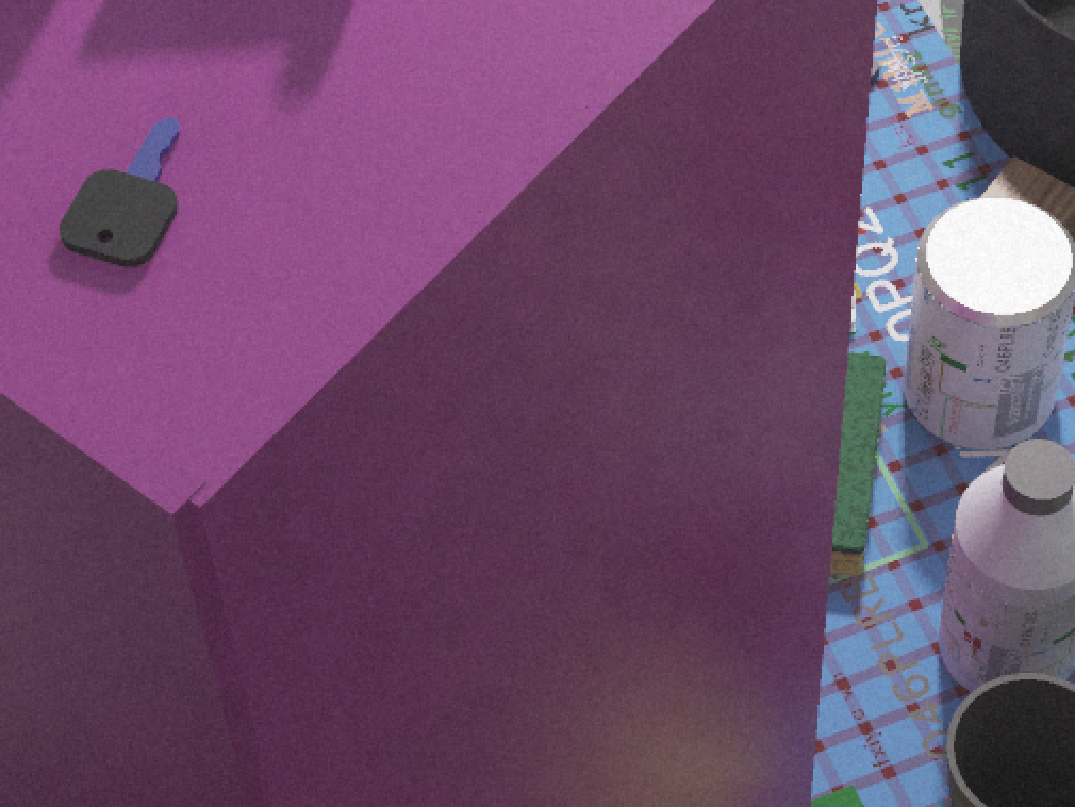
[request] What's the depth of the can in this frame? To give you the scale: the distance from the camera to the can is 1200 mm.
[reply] 1200 mm
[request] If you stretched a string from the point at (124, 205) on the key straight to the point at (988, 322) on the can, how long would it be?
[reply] 597 mm
